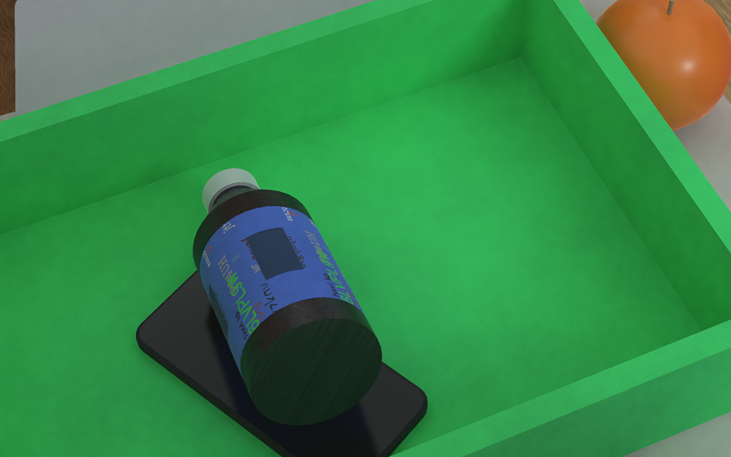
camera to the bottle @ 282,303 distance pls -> Approx. 634 millimetres.
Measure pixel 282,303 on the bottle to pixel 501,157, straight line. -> Approx. 209 millimetres.
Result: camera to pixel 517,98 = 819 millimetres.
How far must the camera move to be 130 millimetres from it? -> 689 millimetres.
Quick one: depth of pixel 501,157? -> Approx. 795 millimetres.
